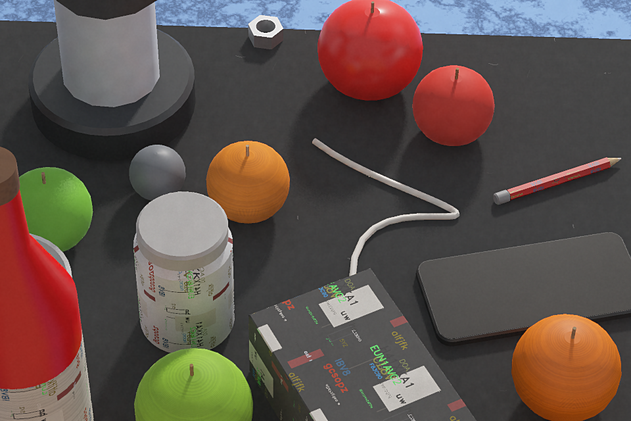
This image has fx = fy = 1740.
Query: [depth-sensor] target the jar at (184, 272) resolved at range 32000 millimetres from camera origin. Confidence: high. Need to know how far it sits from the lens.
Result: Roughly 1165 millimetres. The 32000 millimetres figure must have the wrong number or unit.
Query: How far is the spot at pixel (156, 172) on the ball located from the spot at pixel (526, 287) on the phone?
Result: That's roughly 286 millimetres.
